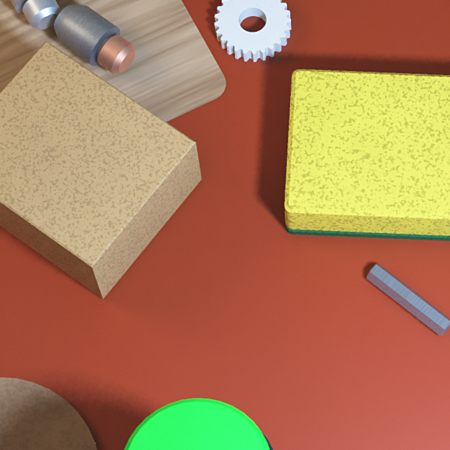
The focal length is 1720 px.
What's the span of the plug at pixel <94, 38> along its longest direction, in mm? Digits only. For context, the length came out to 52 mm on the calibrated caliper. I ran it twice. 52
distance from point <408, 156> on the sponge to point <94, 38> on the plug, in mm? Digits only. 200
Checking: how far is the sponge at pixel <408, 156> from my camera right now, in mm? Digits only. 976
